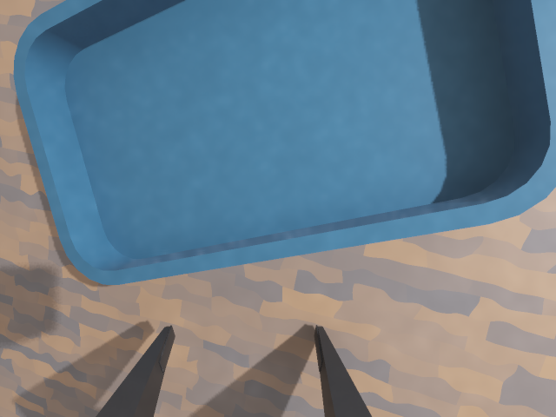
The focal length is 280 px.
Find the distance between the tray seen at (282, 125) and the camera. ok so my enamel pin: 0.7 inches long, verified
4.7 inches

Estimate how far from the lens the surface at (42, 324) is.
6.9 inches

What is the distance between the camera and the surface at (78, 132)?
5.7 inches

